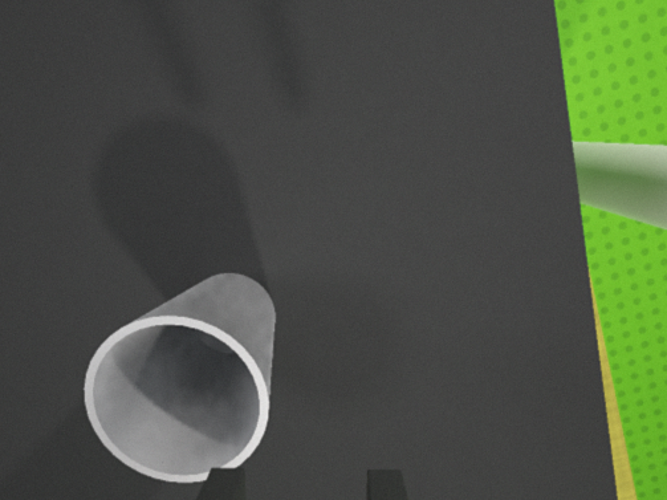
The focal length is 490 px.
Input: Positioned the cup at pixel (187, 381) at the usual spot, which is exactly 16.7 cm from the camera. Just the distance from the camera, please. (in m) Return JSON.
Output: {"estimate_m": 0.167}
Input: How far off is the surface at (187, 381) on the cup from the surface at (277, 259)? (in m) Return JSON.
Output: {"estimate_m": 0.053}
